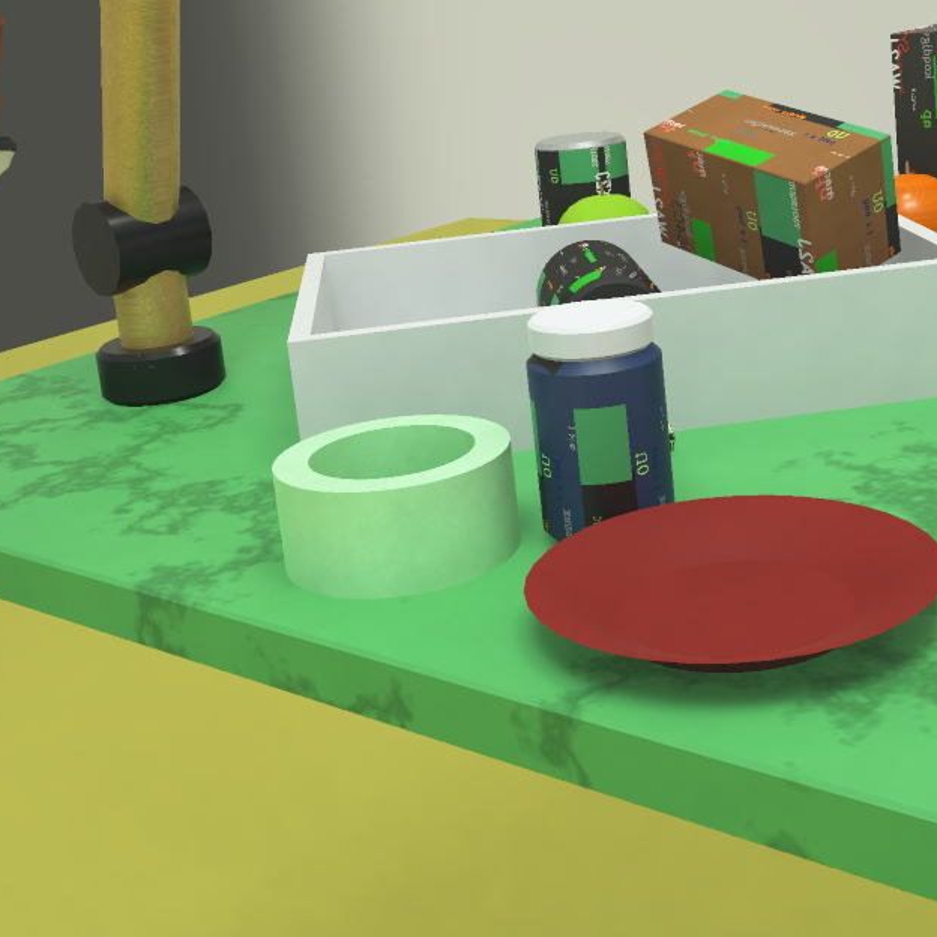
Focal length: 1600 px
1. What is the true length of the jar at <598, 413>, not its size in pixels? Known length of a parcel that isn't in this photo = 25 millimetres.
97 millimetres
